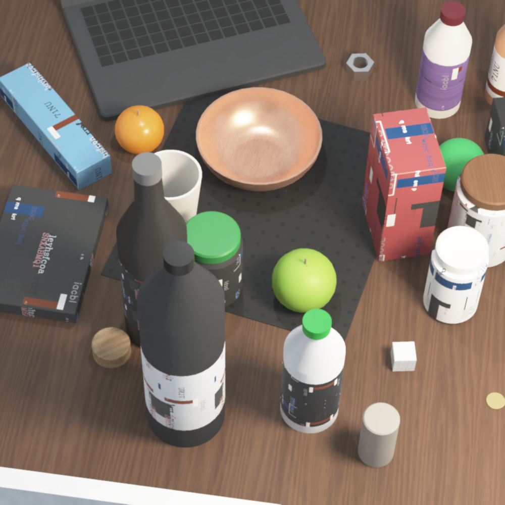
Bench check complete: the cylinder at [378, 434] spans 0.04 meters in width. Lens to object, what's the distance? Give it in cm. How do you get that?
Real size = 4.0 cm (from the question)
Opposite edges: (360, 431), (396, 438)
Apparent size = sqrt((396 - 360)^2 + (438 - 431)^2) = 37 px
Focal length: about 1490 px
Distance from the camera = focal length * real size / apparent size = 1490 * 4.0 / 37 = 161.1 cm
